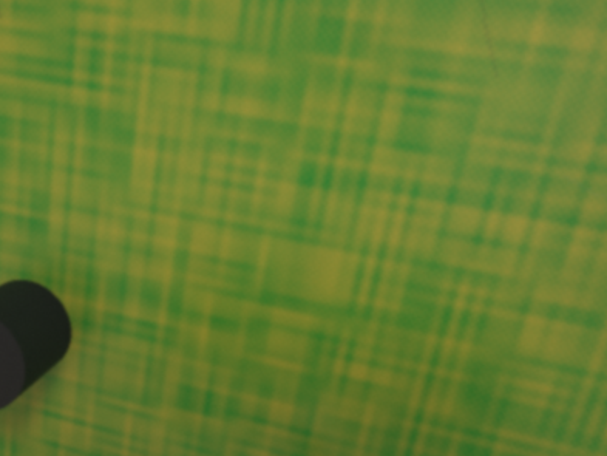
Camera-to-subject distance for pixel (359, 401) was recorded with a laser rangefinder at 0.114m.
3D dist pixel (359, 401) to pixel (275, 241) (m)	0.039
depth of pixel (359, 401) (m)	0.114
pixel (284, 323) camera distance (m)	0.112
